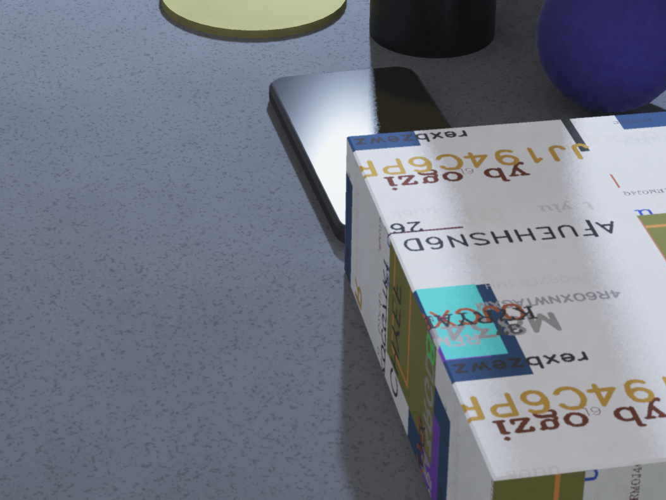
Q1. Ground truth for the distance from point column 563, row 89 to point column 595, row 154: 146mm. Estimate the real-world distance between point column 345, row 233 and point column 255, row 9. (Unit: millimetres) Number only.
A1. 240

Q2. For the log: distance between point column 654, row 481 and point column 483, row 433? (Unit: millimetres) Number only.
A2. 50

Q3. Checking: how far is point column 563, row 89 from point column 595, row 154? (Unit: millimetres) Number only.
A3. 146

